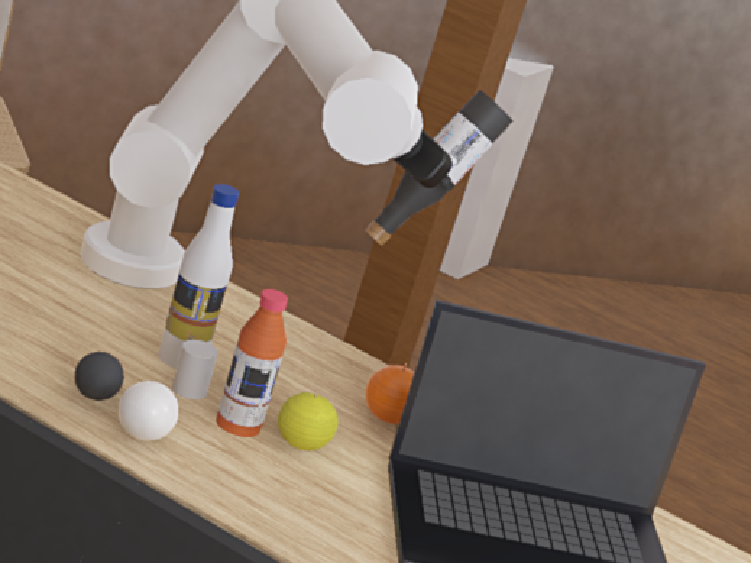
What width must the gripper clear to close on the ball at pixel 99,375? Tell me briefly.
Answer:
Close to 0.06 meters.
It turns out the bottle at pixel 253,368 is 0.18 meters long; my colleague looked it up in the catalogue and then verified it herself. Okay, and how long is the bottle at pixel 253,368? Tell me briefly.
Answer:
No need to estimate: it's 0.18 meters.
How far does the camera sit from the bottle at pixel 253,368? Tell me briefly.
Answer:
Depth: 2.18 meters.
